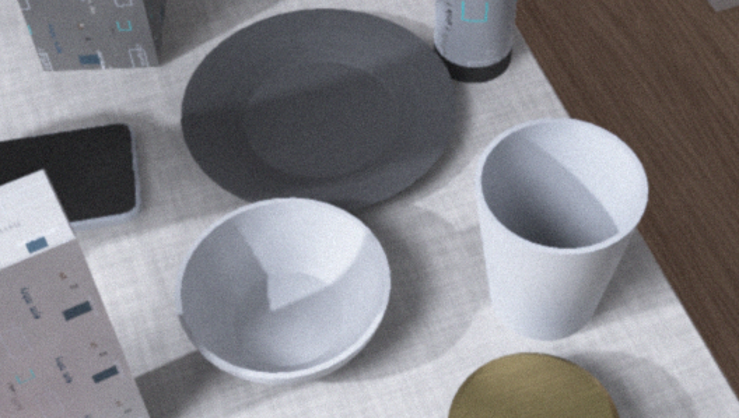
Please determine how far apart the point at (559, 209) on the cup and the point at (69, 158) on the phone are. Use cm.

29.1

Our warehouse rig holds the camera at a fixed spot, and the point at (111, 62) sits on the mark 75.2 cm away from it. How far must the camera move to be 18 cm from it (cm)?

57.2

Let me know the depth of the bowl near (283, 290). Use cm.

64.8

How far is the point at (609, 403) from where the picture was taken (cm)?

56.5

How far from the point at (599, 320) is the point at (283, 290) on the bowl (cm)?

17.5

